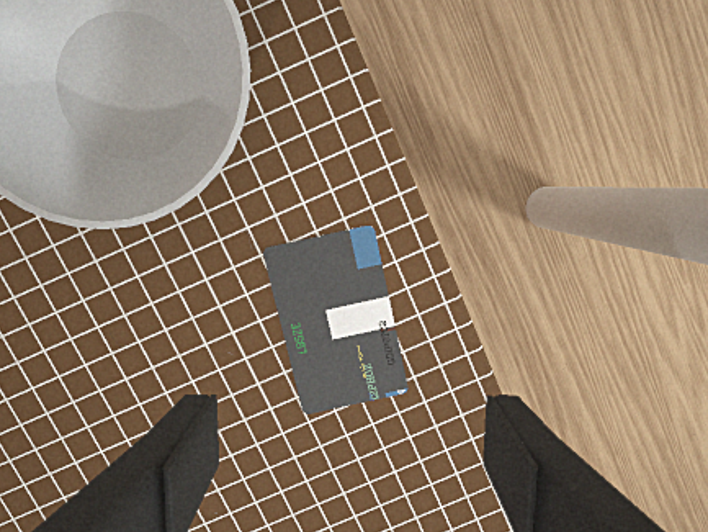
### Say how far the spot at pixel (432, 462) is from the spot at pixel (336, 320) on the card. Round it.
approx 9 centimetres

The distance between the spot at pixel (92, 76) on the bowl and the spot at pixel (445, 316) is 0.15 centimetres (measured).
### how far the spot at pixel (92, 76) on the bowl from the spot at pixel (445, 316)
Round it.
That 0.15 centimetres doesn't fit this picture. I'd estimate 19 centimetres.

